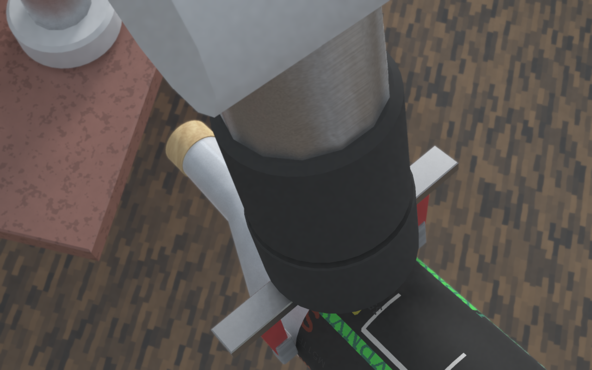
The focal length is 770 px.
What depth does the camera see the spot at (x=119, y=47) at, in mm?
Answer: 712
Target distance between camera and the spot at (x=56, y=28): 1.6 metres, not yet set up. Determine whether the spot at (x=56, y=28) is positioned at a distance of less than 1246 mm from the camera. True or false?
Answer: true
